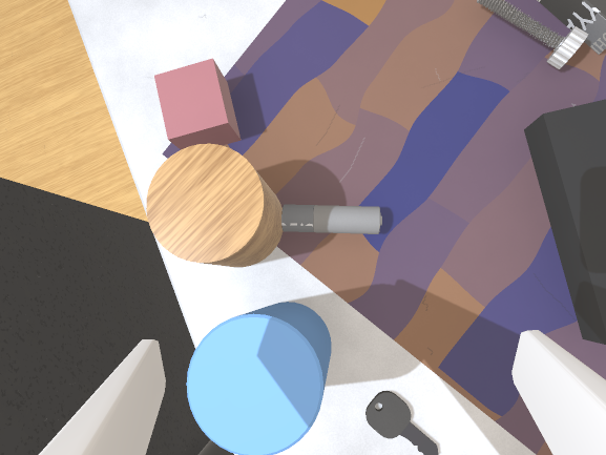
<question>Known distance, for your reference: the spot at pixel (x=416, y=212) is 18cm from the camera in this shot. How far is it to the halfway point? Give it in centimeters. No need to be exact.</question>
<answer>9</answer>
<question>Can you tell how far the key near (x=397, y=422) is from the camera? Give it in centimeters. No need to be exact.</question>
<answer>17</answer>
